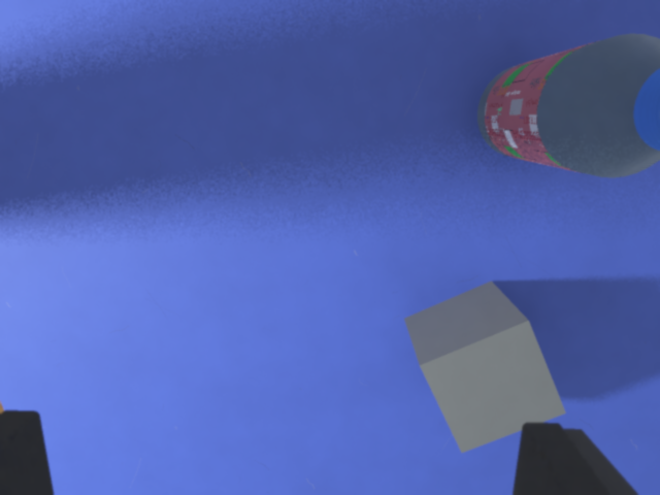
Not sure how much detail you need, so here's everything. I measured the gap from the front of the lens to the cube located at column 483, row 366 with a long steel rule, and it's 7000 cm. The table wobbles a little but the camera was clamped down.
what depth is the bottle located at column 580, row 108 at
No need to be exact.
It's about 18 cm away.

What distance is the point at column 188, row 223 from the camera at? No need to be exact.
31 cm from the camera.

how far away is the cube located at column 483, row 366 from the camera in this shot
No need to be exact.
Roughly 26 cm. The 7000 cm figure must have the wrong number or unit.

